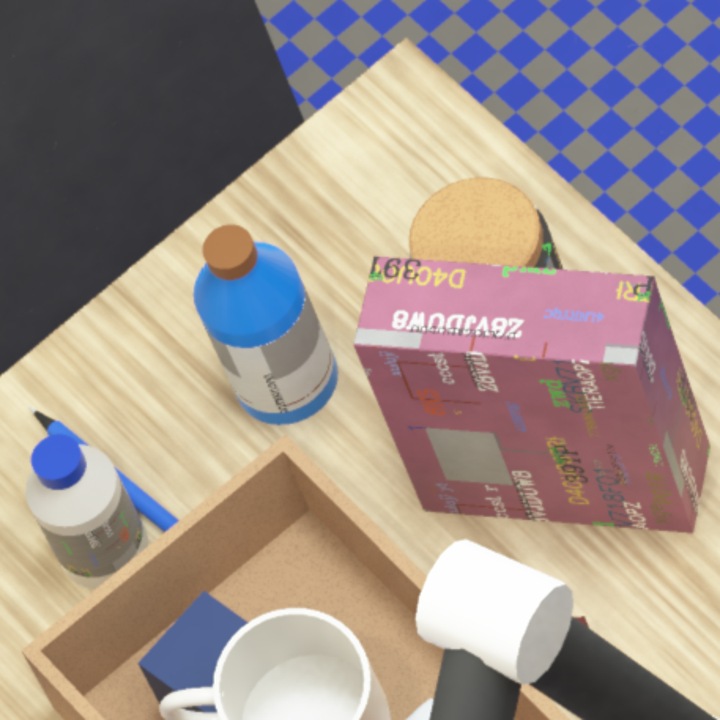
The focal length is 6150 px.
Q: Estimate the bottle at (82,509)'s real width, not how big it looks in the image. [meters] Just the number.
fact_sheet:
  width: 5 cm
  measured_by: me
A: 0.05
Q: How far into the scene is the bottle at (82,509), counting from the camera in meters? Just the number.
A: 3.3
